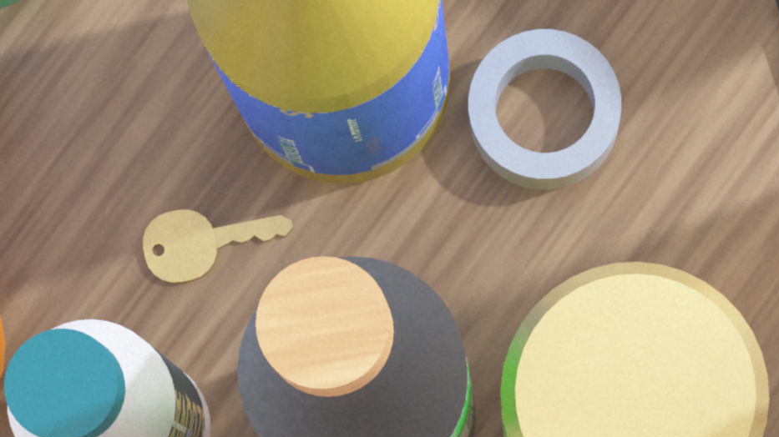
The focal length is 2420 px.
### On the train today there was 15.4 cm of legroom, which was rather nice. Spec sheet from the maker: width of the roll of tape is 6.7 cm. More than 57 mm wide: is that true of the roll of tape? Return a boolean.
True

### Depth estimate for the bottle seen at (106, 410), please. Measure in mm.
890 mm from the camera.

